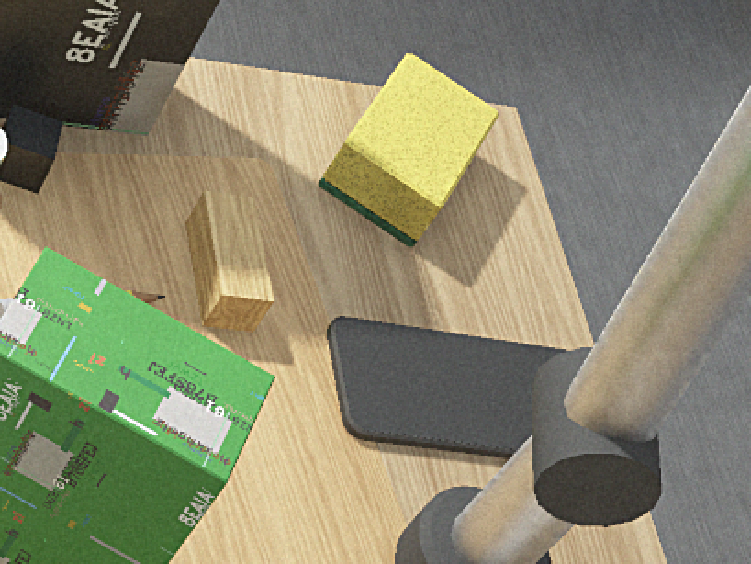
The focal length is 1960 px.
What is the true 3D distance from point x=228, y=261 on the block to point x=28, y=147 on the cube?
119 mm
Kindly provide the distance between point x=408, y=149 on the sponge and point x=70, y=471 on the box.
409 mm
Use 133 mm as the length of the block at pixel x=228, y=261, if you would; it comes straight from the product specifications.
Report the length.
133 mm
